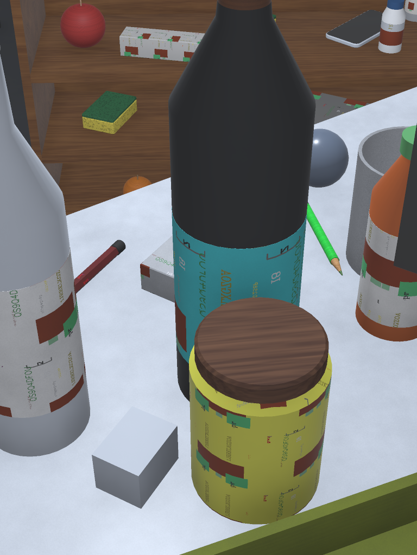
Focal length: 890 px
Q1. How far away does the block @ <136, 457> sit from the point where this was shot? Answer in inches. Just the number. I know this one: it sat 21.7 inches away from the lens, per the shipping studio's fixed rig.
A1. 21.7

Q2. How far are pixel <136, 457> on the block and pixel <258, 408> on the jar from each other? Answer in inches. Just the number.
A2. 4.2

